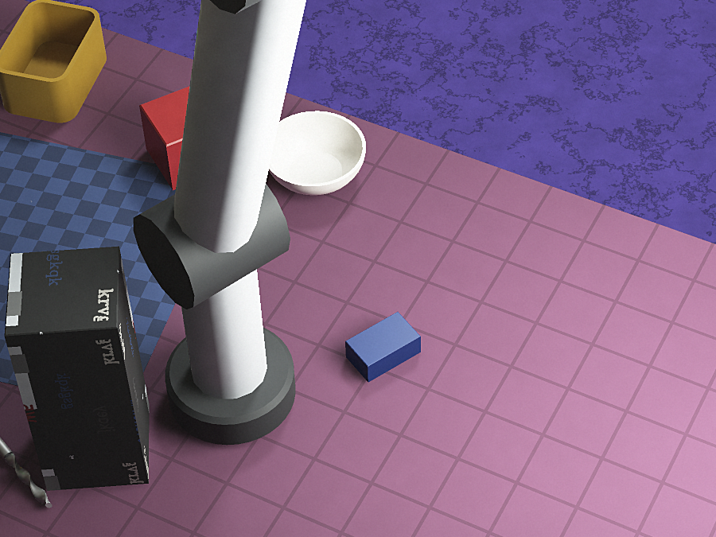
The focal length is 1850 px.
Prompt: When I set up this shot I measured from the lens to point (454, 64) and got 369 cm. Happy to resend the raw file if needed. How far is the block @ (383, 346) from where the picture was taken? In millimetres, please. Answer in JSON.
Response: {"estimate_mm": 1820}

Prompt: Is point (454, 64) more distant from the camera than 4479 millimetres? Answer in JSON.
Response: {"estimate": false}

